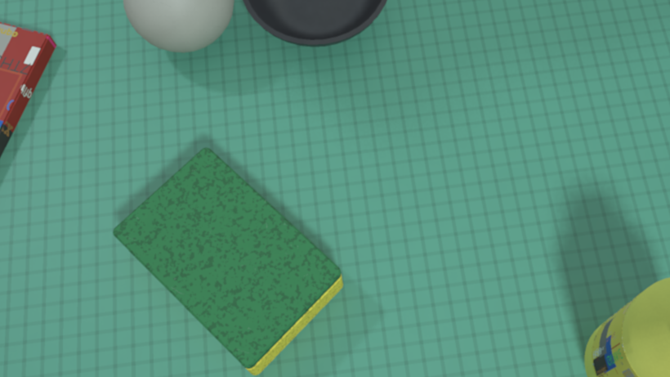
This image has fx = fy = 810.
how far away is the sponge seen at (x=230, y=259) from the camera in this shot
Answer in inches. 15.8 inches
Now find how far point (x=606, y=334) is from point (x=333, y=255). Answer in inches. 5.6 inches
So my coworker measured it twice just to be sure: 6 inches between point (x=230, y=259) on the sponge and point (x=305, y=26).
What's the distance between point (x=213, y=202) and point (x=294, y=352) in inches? 3.4 inches
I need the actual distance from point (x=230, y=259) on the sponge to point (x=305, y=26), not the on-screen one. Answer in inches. 6 inches
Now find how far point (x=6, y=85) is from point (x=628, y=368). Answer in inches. 14 inches
